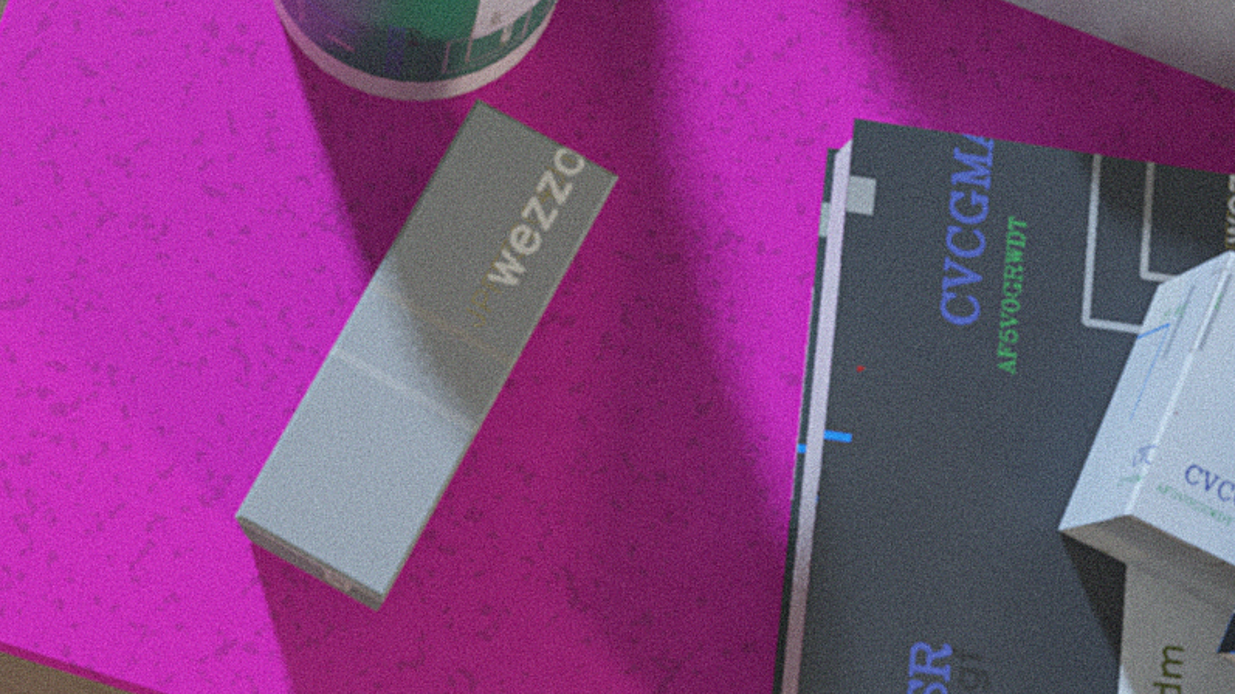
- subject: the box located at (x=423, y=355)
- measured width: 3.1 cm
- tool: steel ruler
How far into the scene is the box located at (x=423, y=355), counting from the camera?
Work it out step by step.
Physical span ≈ 3.1 cm (your figure)
Edge pixels: (351, 312), (496, 393)
Span in pixels = √((496 − 351)² + (393 − 312)²) = 166 px
Focal length ≈ 2220 px
Distance from the camera = focal length × physical span / span in pixels = 2220 × 3.1 / 166 = 41.5 cm
